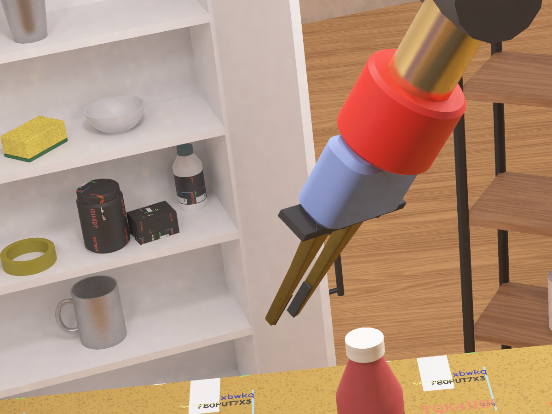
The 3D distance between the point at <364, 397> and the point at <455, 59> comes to 14 inches.
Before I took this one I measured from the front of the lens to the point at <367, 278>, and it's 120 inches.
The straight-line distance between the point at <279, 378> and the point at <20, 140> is 43 inches.
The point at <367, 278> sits 120 inches from the camera.
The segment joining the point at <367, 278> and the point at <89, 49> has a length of 39 inches.
